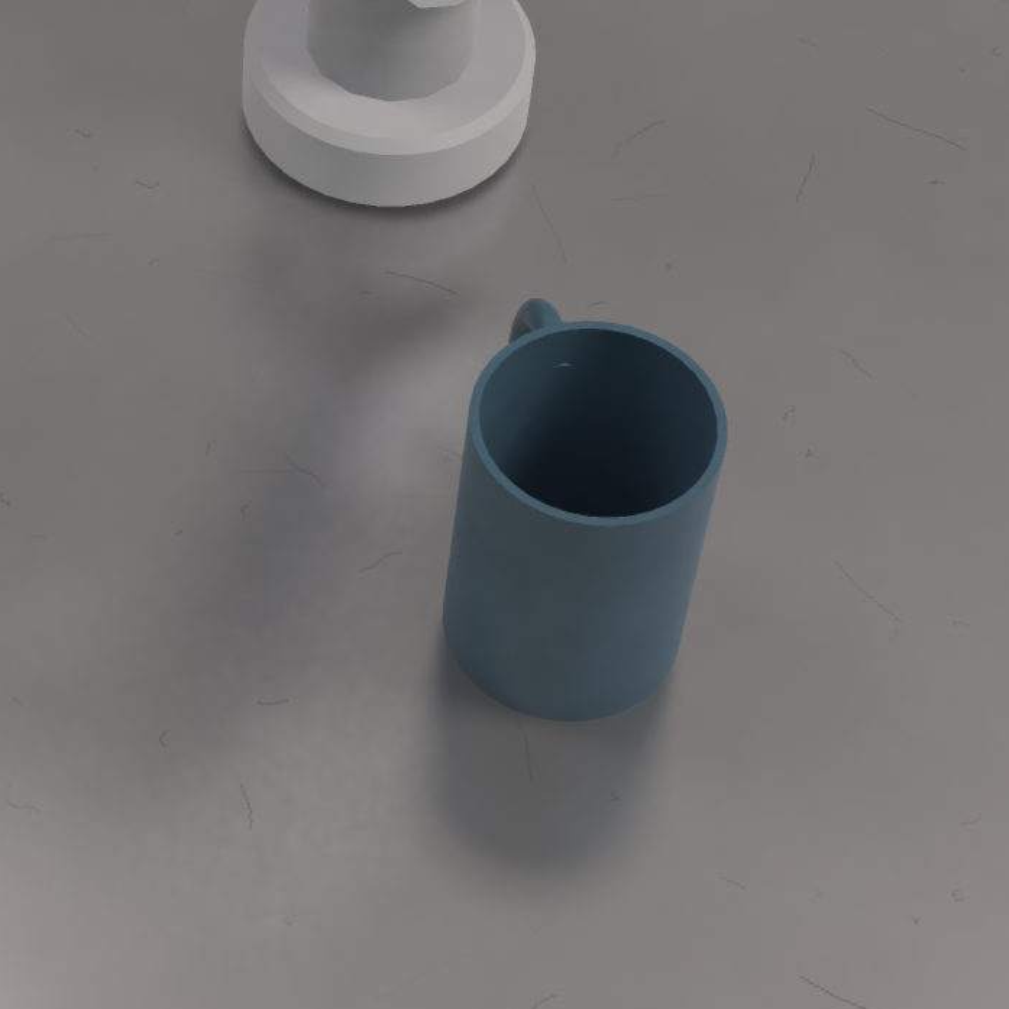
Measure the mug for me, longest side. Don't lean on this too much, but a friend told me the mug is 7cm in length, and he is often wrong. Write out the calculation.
Depth: about 107.3 cm
Opposite edges: (530, 714), (621, 325)
Size in the image = sqrt((621 - 530)^2 + (714 - 325)^2) = 400 px
Focal length: about 3440 px
Real size = depth * size in the image / focal length = 107.3 * 400 / 3440 = 12.5 cm
